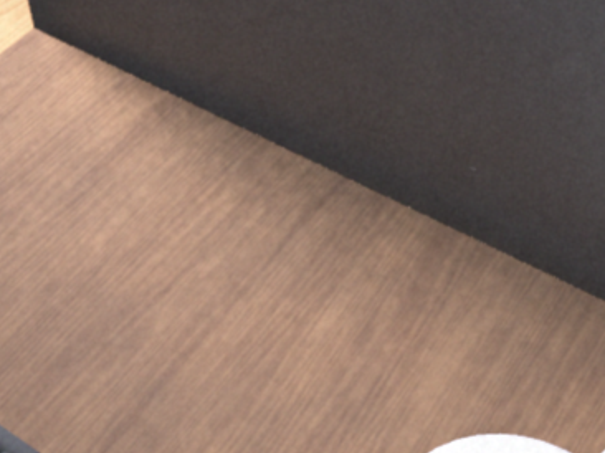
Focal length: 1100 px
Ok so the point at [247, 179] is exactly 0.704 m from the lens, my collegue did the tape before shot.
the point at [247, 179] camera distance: 0.704 m
